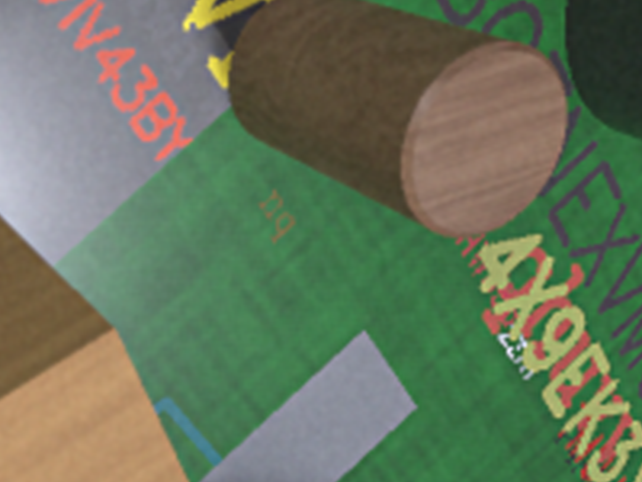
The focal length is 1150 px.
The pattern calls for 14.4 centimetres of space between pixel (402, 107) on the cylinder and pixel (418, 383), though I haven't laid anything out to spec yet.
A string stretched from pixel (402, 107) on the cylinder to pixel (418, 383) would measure 10.7 centimetres.
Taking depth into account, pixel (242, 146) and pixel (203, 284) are 2.8 centimetres apart.
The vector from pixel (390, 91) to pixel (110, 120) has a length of 5.2 centimetres.
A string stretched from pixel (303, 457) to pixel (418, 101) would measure 10.9 centimetres.
